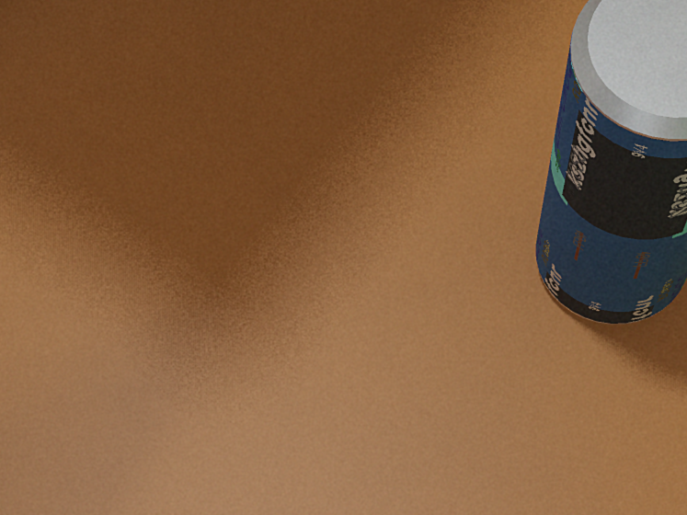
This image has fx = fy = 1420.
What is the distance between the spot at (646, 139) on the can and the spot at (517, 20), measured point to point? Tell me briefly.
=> Straight line: 17.9 centimeters.
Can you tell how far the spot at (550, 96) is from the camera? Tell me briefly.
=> Estimated at 51.8 centimeters.
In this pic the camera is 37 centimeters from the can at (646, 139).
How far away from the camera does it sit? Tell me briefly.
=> Depth: 37 centimeters.
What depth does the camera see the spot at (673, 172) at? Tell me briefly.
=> 38.4 centimeters from the camera.
